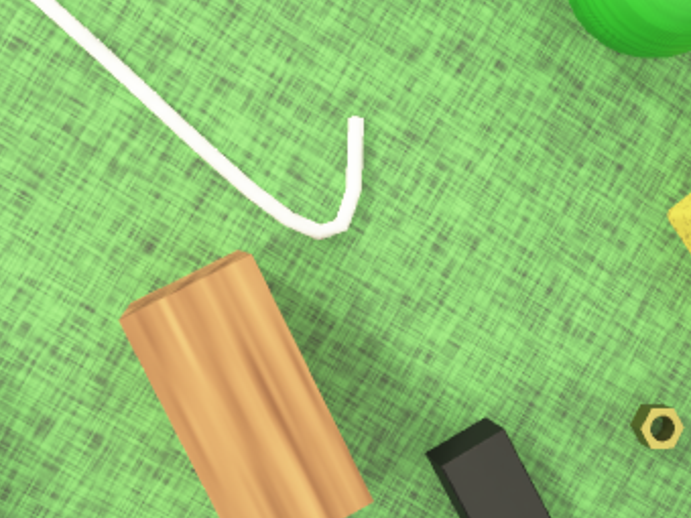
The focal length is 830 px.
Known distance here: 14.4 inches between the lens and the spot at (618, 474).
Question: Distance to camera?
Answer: 14.4 inches

